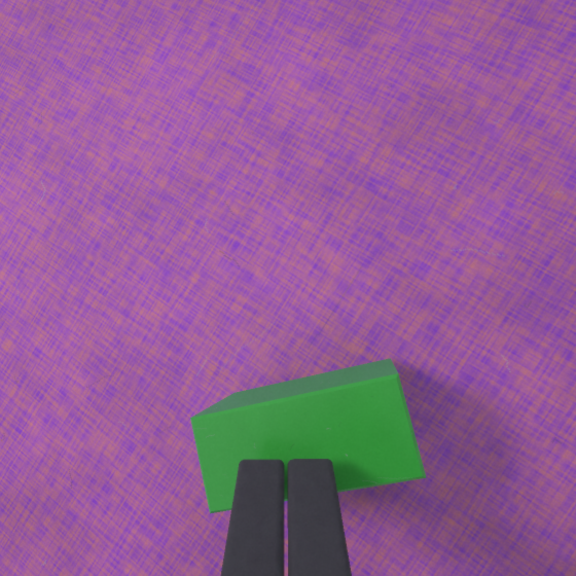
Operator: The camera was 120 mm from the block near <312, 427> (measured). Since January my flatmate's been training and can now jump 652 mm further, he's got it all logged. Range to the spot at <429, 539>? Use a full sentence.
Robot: The spot at <429, 539> is at a depth of 153 mm.
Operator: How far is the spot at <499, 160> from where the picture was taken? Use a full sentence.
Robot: The z-distance from the camera to the spot at <499, 160> is 157 mm.
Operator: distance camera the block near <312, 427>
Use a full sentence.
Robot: The block near <312, 427> is at a depth of 120 mm.
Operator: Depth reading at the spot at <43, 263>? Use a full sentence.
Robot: In camera coordinates, the spot at <43, 263> has a depth of 196 mm.
